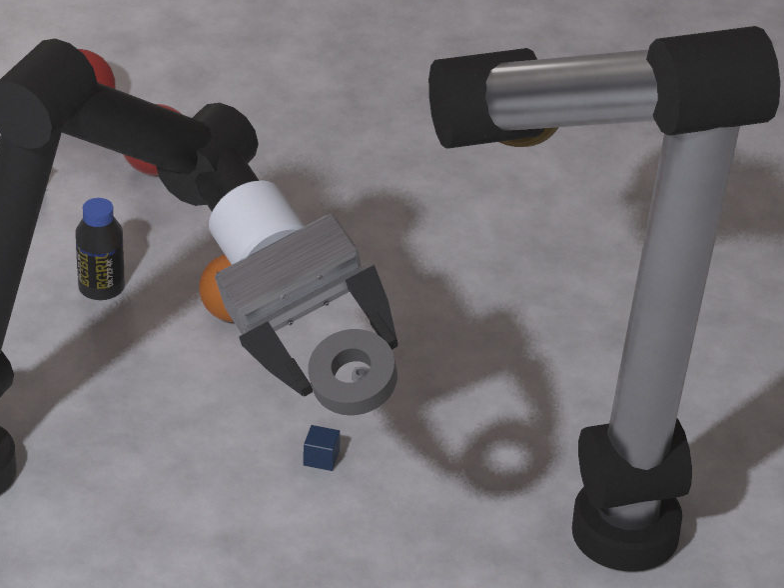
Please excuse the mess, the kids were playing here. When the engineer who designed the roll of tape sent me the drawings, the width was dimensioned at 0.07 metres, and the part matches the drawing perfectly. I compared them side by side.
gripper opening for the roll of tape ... 0.07 metres
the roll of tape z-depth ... 2.1 metres
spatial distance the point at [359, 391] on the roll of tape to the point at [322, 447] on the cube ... 0.37 metres
